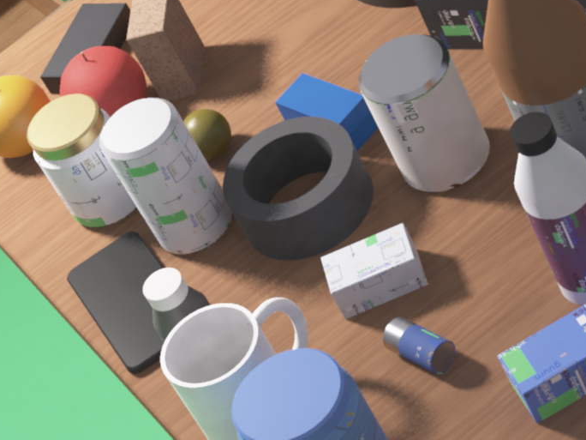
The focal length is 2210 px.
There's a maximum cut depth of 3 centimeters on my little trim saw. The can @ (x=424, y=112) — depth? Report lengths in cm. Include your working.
Actual size ≈ 7.3 cm
Edge pixels: (382, 134), (466, 92)
Apparent size = √((466 − 382)² + (134 − 92)²) = 94 px
Distance from the camera = focal length × actual size / apparent size = 2210 × 7.3 / 94 = 171.6 cm
